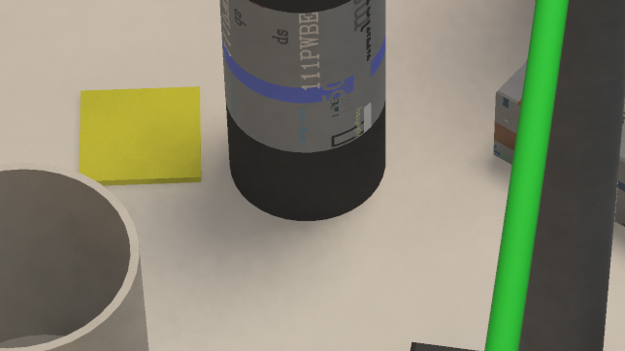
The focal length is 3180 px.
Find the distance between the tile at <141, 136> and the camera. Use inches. About 48.3 inches from the camera.
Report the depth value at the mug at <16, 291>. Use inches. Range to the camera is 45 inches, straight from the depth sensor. The answer is 45 inches.
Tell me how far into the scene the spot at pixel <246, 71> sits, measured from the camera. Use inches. 45.3 inches.
